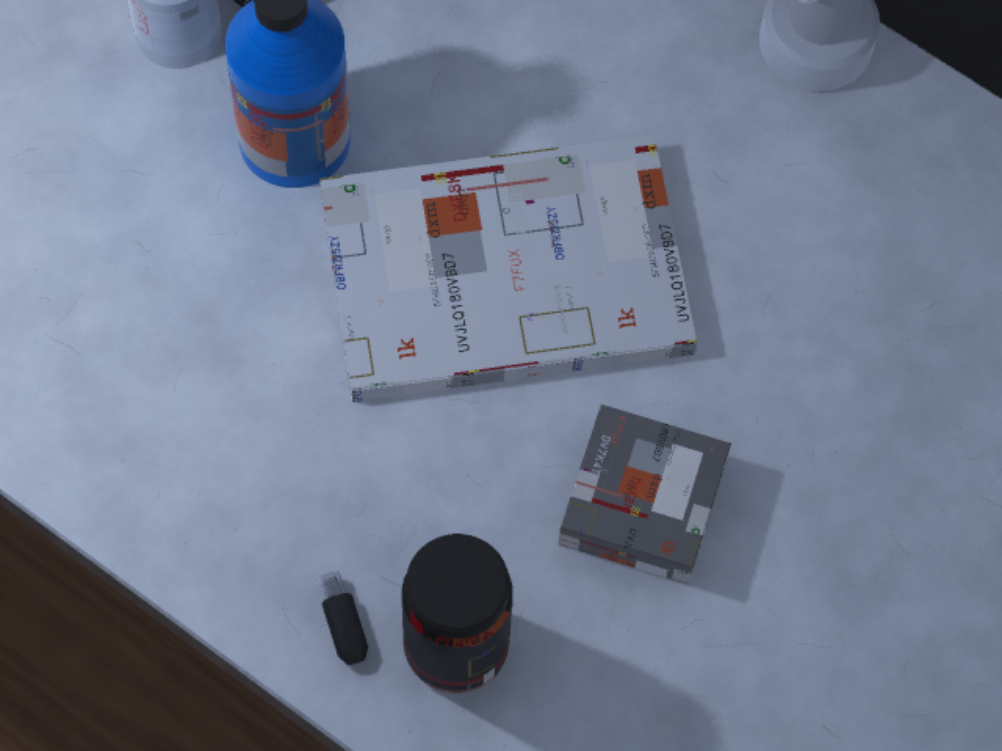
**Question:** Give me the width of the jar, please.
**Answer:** 0.2 feet

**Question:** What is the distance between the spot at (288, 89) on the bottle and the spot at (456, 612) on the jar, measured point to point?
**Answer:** 1.1 feet

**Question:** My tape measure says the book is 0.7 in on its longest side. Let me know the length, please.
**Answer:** It looks closer to 0.7 feet, so I'd double-check that 0.7 in.

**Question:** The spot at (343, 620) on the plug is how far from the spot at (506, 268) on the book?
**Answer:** 0.8 feet

